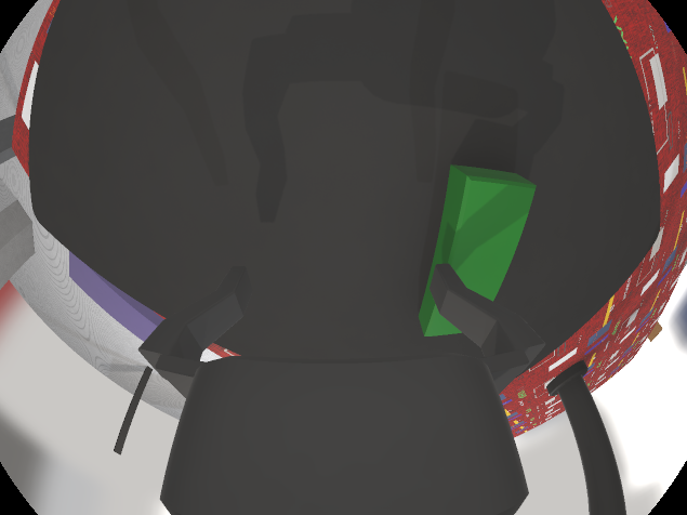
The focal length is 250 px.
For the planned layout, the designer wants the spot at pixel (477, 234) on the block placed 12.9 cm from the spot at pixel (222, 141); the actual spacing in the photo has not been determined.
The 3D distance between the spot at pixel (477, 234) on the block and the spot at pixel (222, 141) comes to 12.3 cm.
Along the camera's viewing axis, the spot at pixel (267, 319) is 16.1 cm out.
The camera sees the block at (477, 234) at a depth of 10.1 cm.
